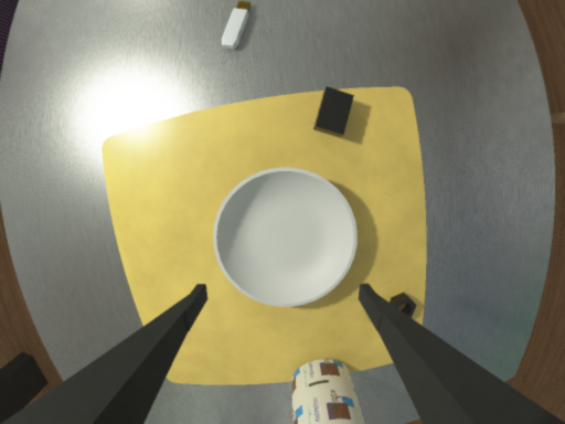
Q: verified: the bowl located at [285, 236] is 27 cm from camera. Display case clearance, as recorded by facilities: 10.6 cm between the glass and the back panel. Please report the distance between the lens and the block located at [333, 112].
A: That's 23.4 cm.
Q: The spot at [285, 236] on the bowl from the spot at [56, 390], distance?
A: It comes to 23.8 cm.
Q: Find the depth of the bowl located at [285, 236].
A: The answer is 27 cm.
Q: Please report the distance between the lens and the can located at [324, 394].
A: The depth is 23.1 cm.
